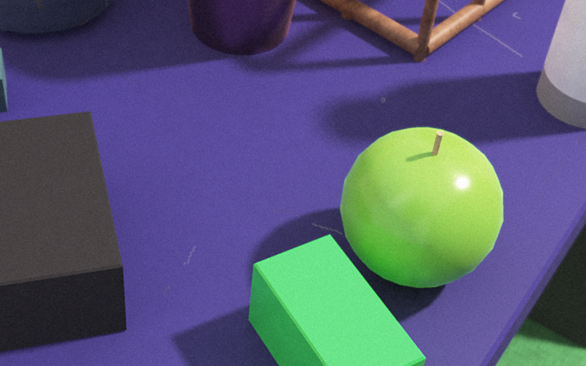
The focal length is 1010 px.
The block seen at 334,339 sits 337 millimeters from the camera.
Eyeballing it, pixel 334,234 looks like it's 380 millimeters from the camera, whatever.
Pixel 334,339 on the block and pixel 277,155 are 128 millimeters apart.
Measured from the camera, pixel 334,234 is 416 millimeters away.
